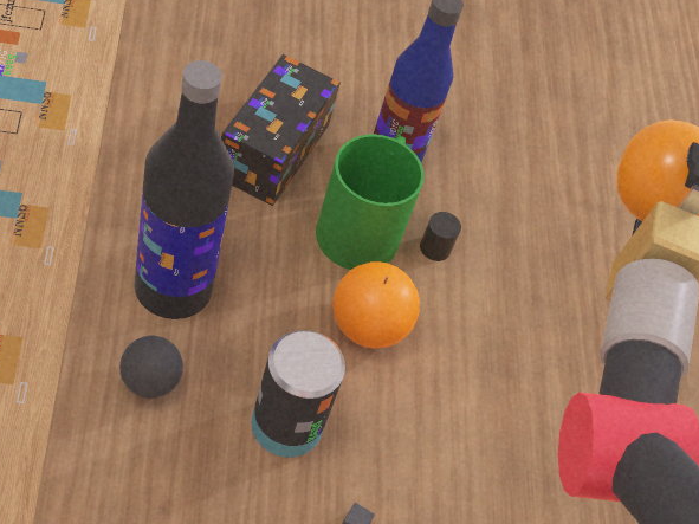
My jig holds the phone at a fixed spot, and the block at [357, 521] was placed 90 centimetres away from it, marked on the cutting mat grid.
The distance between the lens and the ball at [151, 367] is 90.9 centimetres.
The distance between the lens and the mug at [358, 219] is 99.2 centimetres.
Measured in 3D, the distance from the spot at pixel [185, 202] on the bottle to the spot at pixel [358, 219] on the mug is 17.8 centimetres.
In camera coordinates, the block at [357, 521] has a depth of 90 centimetres.
